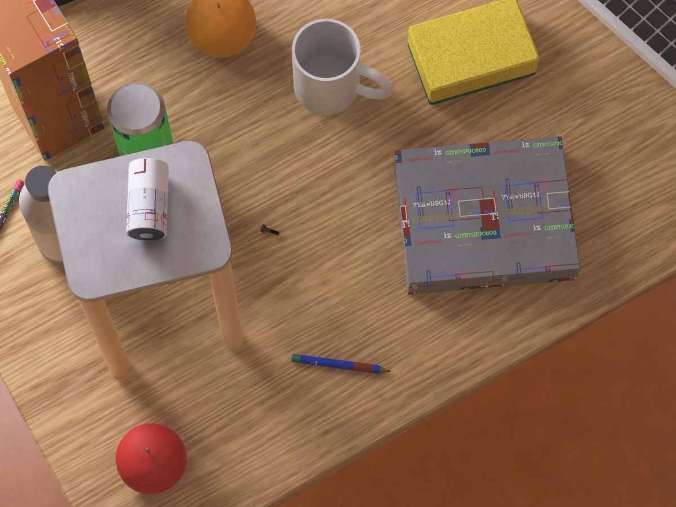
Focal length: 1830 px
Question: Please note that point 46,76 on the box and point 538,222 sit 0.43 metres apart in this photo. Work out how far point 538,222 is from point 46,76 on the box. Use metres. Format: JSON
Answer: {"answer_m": 0.43}

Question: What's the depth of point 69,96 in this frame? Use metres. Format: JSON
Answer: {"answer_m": 1.53}

